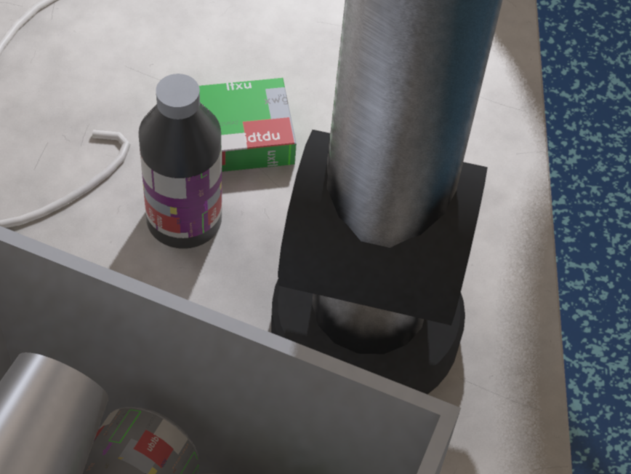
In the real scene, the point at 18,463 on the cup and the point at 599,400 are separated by 127.4 centimetres, point to point.
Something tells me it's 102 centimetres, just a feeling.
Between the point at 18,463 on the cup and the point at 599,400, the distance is 127.4 centimetres.
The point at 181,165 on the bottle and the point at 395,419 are 28.7 centimetres apart.
